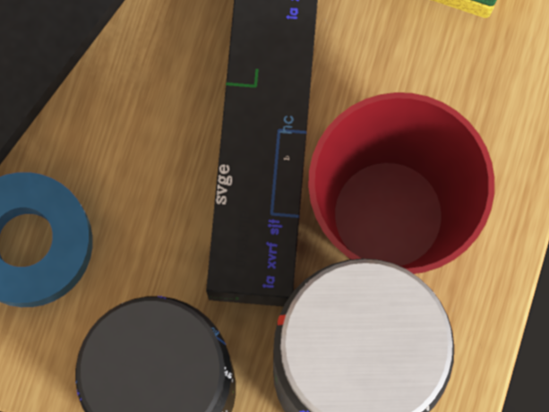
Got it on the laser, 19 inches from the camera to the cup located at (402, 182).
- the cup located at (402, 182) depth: 19 inches
